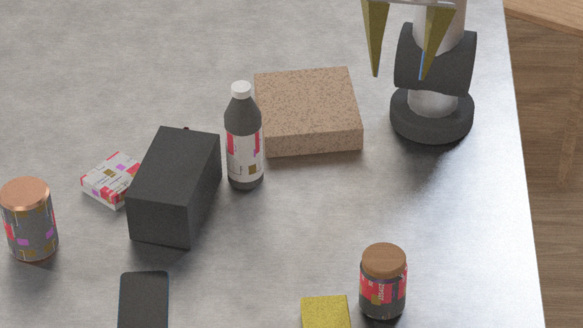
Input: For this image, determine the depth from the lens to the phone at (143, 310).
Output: The phone at (143, 310) has a depth from the camera of 1.8 metres.
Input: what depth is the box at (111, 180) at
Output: The camera sees the box at (111, 180) at a depth of 1.98 metres.
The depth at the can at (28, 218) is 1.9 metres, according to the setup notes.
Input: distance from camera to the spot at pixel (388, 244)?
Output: The spot at pixel (388, 244) sits 1.84 metres from the camera.
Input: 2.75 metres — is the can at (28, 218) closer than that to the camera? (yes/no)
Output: yes
